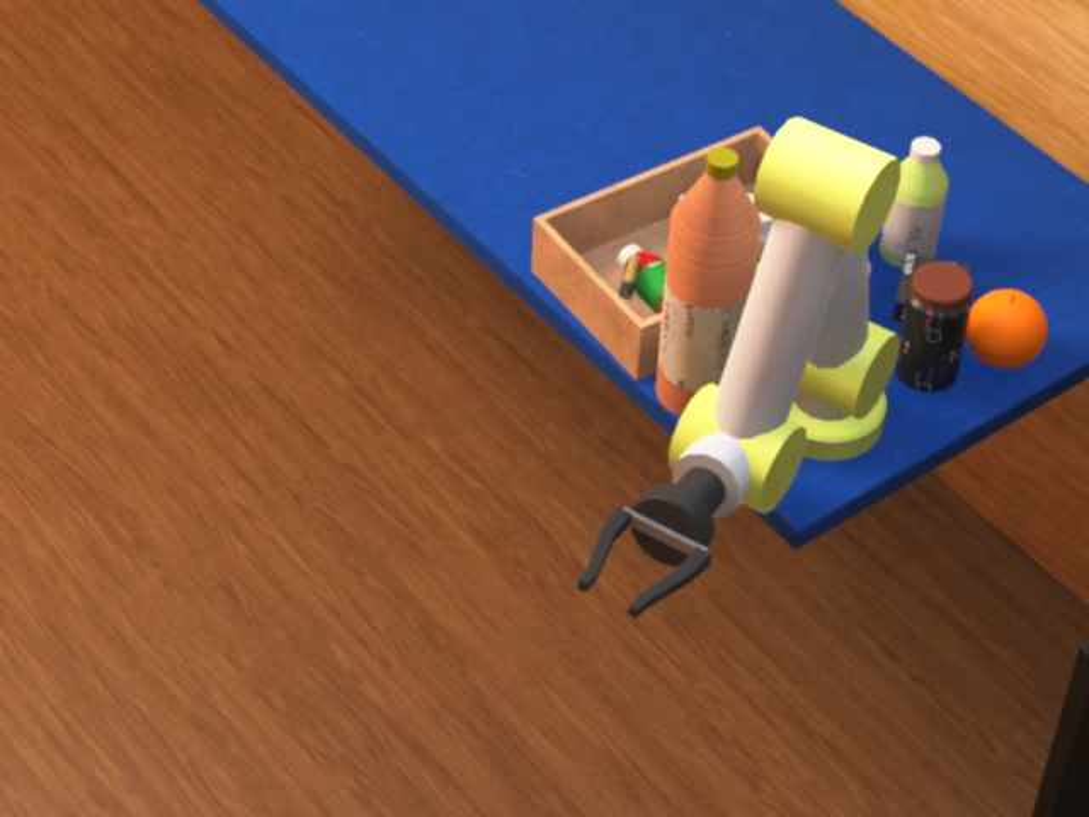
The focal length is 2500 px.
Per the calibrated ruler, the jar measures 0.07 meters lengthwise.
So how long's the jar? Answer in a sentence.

The true length of the jar, not its pixel size, is 0.07 meters.

